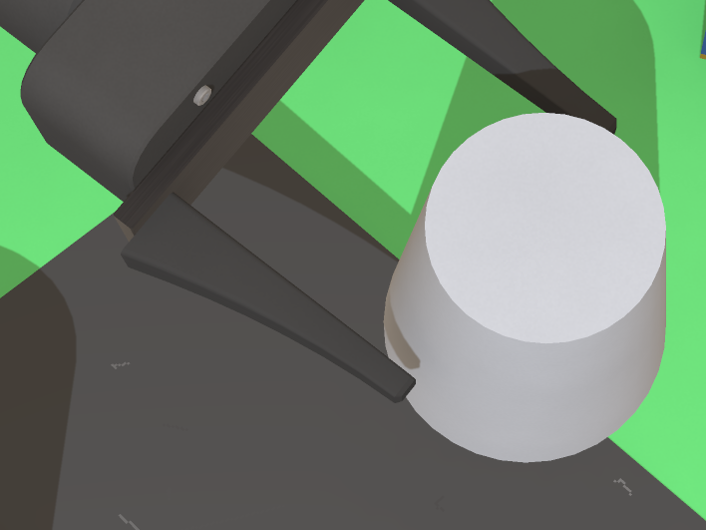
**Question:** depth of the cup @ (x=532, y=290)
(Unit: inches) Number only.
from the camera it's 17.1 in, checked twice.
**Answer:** 17.1

